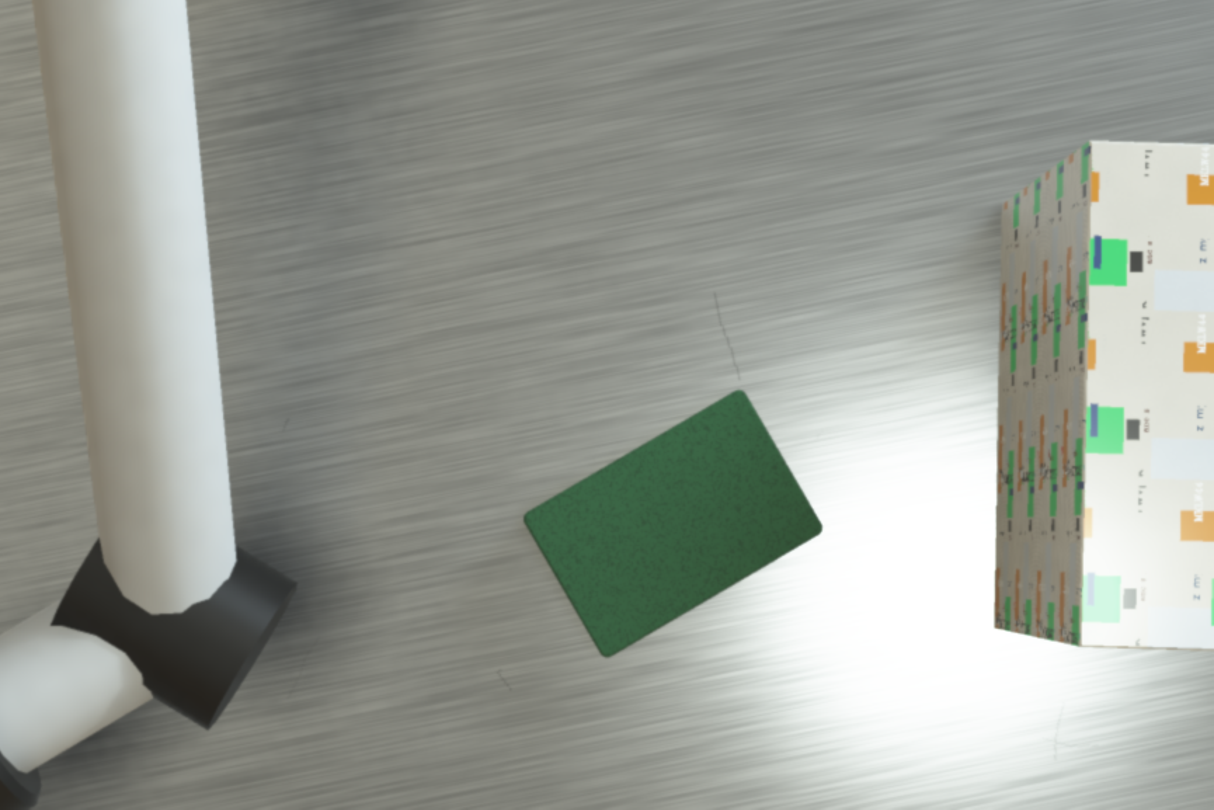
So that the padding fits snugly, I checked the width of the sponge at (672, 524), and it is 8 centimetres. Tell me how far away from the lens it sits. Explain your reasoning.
Real size ~ 8.0 cm (given)
Edge pixels: (631, 452), (715, 595)
Size in pixels = sqrt((715 - 631)**2 + (595 - 452)**2) = 166 px
Focal length ~ 3410 px
Depth = focal length * real size / size in pixels = 3410 * 8.0 / 166 = 164.3 cm
